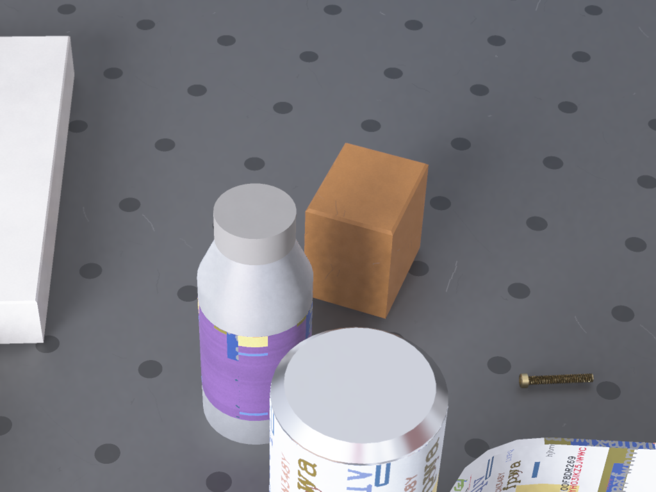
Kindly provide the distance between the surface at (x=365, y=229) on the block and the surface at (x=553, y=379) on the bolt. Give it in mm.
101
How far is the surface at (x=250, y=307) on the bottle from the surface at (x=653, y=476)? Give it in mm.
164
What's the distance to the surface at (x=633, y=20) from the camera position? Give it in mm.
794
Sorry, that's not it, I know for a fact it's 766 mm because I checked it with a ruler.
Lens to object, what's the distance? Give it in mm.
766
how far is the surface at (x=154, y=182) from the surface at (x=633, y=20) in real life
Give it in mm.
286
